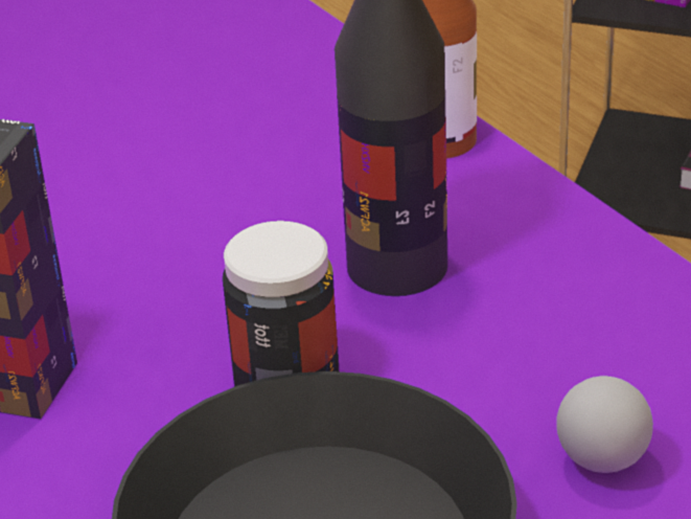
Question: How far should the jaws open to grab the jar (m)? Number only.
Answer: 0.071

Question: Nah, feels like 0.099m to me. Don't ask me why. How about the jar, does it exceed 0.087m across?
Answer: no

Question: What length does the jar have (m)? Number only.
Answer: 0.1

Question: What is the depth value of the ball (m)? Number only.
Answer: 1.033

